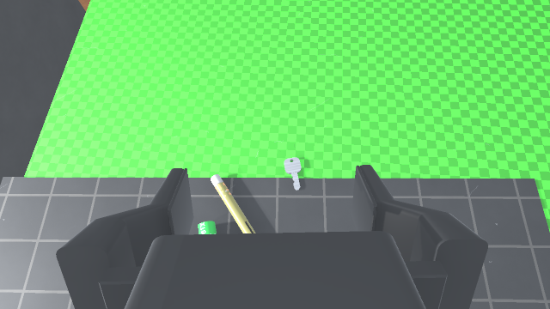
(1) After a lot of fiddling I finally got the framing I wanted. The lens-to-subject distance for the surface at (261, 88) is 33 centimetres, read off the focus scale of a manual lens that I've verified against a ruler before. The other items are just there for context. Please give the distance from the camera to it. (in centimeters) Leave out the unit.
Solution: 33
